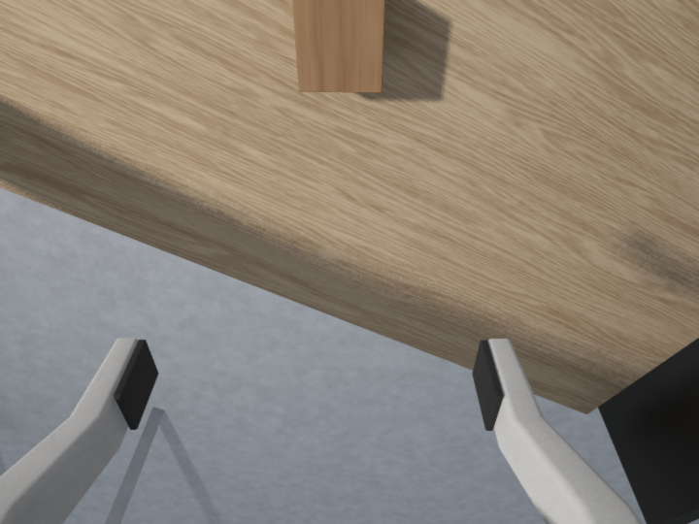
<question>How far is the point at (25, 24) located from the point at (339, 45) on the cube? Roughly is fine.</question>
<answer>about 23 cm</answer>
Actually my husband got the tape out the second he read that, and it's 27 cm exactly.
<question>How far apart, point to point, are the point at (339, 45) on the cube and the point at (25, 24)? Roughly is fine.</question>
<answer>27 cm</answer>
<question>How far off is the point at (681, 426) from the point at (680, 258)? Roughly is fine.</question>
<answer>about 25 cm</answer>
